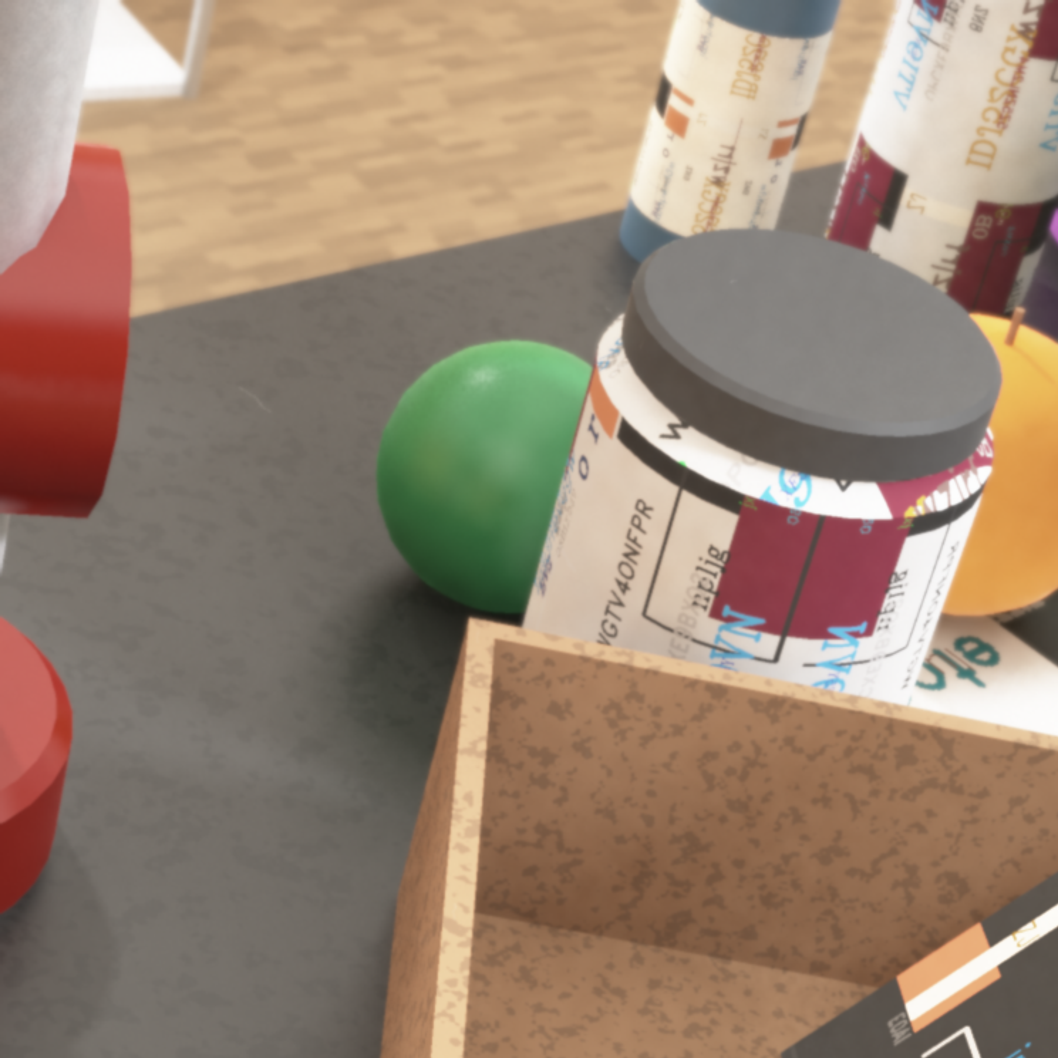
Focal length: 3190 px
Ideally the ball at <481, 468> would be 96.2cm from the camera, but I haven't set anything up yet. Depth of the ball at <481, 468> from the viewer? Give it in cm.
around 74.9cm

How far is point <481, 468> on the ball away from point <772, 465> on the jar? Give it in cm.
around 11.8cm

